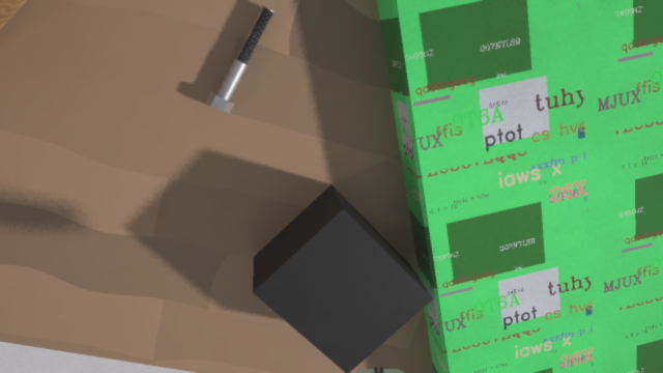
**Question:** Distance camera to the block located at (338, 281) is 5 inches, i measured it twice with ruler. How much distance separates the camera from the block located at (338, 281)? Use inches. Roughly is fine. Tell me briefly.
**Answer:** The camera sees the block located at (338, 281) at a depth of 5 inches.

